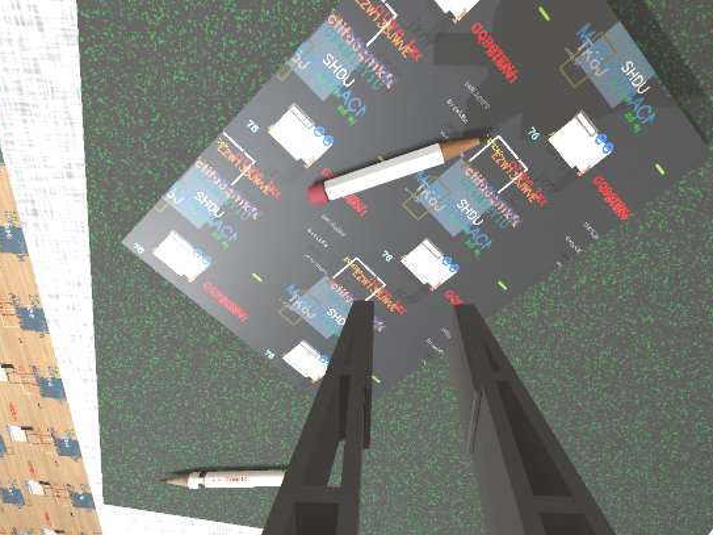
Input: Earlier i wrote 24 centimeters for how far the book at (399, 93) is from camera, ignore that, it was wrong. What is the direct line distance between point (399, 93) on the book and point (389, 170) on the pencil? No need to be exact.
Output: 3 centimeters
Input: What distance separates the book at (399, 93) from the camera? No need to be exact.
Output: 22 centimeters
